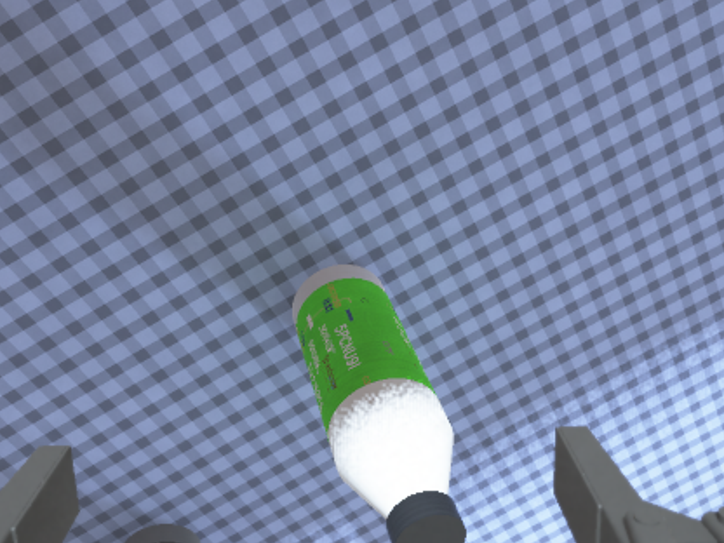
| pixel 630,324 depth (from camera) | 53.2 cm |
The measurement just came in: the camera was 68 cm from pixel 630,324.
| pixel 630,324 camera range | 68 cm |
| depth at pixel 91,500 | 64.1 cm |
